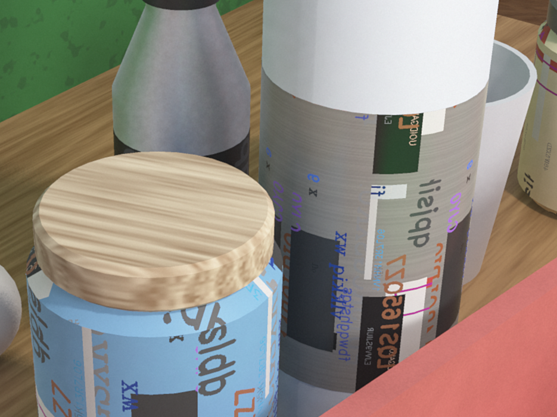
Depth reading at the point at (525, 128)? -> 641 millimeters.
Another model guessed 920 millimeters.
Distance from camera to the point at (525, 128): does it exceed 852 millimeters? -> No.
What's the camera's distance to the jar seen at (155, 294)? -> 353 millimeters.
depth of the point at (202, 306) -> 362 millimeters.
